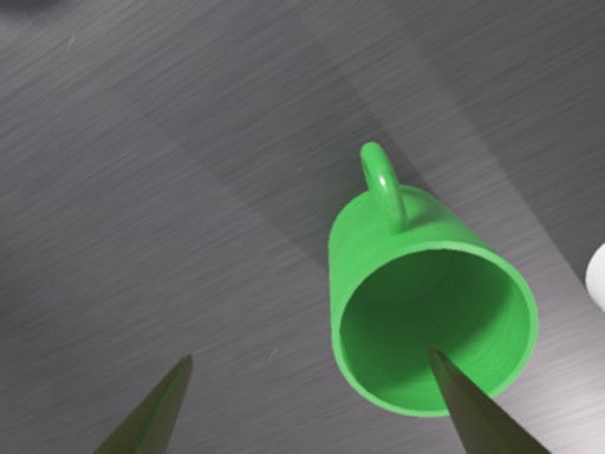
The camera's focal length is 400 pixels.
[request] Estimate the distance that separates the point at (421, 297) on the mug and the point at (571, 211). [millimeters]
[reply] 110 millimeters.
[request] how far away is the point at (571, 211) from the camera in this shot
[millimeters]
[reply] 256 millimeters.
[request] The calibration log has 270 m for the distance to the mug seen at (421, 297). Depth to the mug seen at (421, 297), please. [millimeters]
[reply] I think there's been a mix-up: it looks like 273 millimeters, not 270 m.
